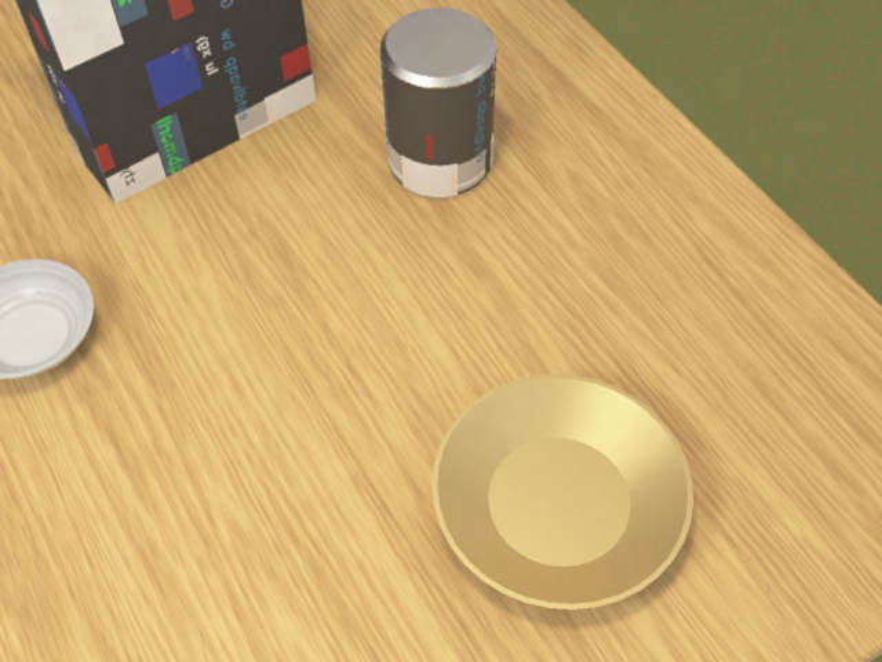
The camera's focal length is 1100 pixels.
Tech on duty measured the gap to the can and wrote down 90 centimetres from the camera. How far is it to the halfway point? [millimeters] 450
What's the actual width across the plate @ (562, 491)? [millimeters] 188
